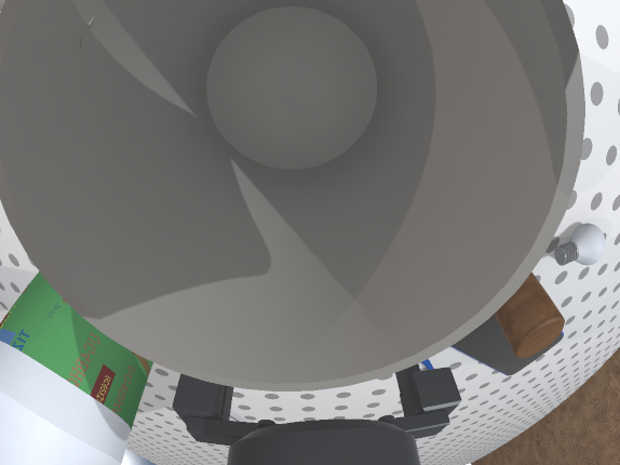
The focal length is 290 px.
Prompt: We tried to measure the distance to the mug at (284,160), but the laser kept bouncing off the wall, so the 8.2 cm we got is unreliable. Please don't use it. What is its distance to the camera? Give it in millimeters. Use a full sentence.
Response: The mug at (284,160) has a depth from the camera of 107 millimeters.

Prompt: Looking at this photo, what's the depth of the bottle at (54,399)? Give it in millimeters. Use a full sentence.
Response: In camera coordinates, the bottle at (54,399) has a depth of 47 millimeters.

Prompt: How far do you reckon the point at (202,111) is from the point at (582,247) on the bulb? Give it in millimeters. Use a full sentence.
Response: As the crow flies, the point at (582,247) on the bulb to the point at (202,111) is 203 millimeters.

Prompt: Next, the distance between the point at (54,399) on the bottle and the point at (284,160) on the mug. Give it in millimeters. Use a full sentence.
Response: The segment joining the point at (54,399) on the bottle and the point at (284,160) on the mug has a length of 110 millimeters.

